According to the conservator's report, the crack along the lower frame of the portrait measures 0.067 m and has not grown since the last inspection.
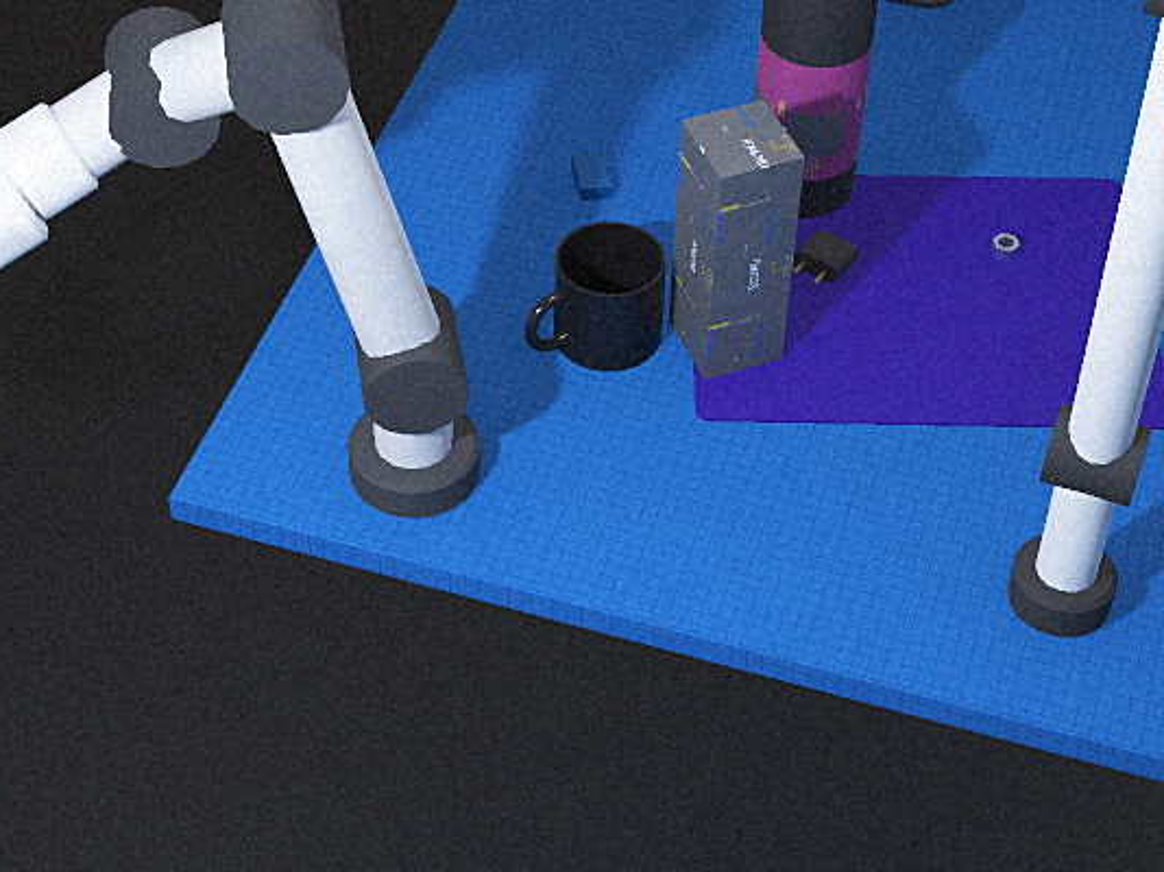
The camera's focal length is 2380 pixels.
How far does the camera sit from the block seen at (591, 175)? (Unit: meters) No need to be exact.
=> 2 m
